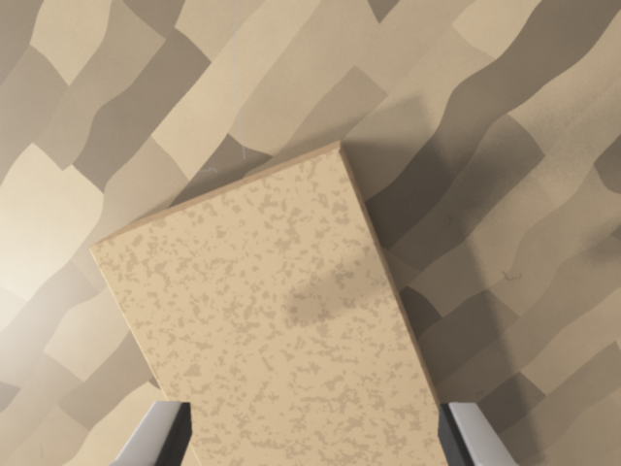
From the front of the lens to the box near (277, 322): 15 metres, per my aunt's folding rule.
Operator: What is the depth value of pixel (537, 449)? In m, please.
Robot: 0.207 metres
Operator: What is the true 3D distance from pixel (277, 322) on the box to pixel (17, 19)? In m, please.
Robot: 0.136 metres
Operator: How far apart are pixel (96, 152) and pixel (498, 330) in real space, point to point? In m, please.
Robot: 0.162 metres
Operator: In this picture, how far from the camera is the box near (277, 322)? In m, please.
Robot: About 0.167 metres, going by the photo. Is 15 metres a typo?
